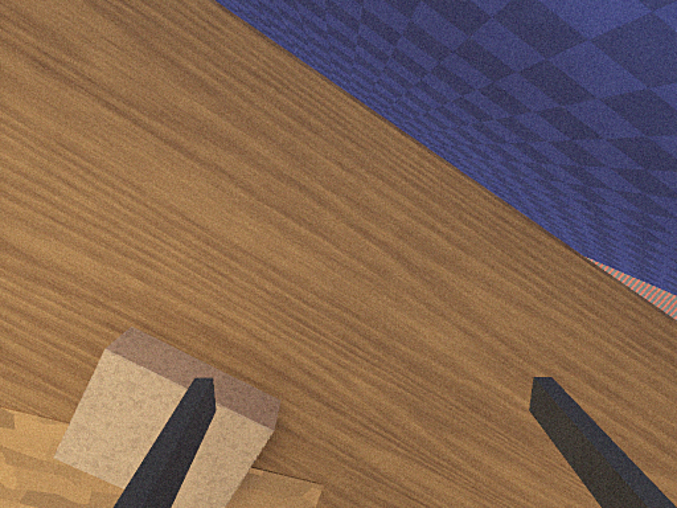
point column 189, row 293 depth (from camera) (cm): 21
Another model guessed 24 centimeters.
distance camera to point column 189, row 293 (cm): 21
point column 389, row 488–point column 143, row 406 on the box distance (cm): 15
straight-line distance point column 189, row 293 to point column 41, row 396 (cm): 11
